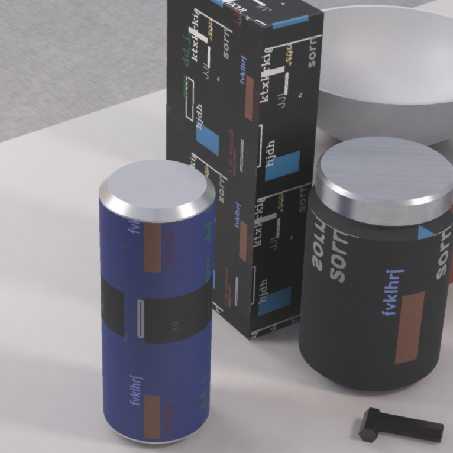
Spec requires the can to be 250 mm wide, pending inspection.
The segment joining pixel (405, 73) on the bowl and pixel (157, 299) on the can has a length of 446 mm.
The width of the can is 52 mm.
